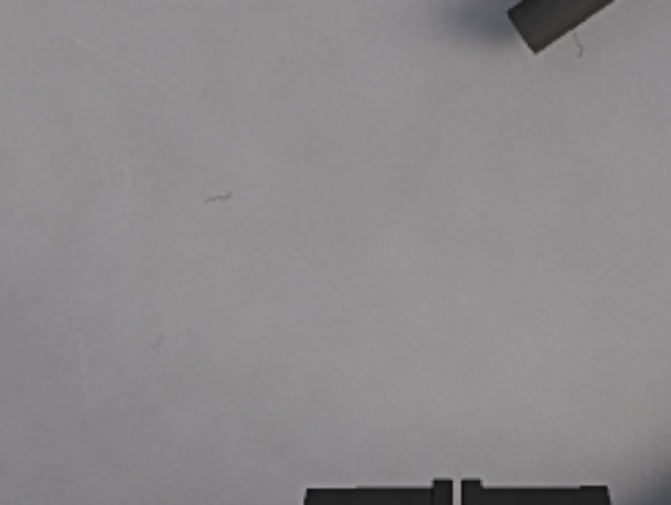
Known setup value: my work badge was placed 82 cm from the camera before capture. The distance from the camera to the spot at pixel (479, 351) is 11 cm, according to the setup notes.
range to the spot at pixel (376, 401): 11 cm.
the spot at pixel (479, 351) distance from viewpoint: 11 cm.
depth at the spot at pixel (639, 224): 10 cm.
